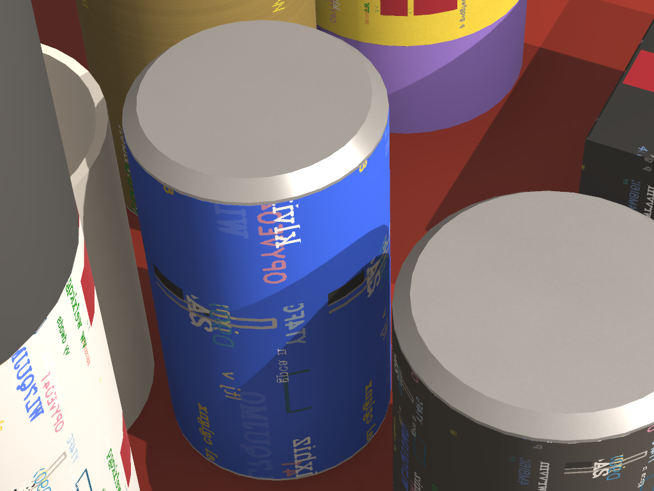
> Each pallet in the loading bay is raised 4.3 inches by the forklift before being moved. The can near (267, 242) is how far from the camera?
14.5 inches
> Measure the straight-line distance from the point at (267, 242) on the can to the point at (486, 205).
2.1 inches
